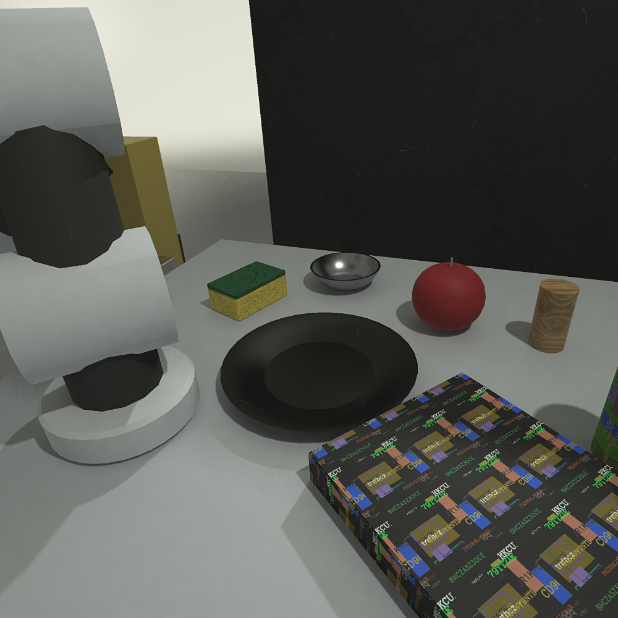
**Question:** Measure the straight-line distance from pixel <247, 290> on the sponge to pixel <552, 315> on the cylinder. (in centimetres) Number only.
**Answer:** 34.1

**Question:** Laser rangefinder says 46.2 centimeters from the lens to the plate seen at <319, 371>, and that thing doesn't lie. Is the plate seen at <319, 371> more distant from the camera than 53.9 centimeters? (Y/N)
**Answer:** N

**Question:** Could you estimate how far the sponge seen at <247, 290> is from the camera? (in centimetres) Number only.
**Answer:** 56

